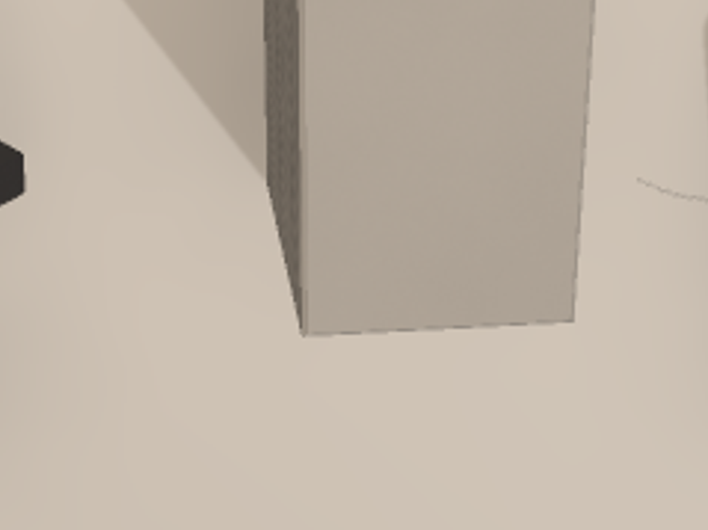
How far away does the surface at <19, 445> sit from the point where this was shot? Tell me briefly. I'd say 0.309 m.
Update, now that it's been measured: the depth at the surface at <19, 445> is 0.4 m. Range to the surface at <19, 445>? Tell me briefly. The depth is 0.4 m.
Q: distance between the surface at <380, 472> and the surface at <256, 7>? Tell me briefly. Straight line: 0.133 m.
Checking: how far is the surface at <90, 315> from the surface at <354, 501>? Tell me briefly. I get 0.09 m.
